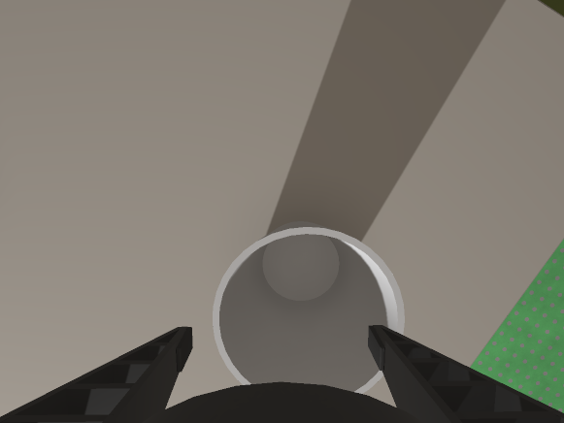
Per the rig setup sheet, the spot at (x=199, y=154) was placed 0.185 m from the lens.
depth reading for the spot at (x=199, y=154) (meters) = 0.185
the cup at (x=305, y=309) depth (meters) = 0.182
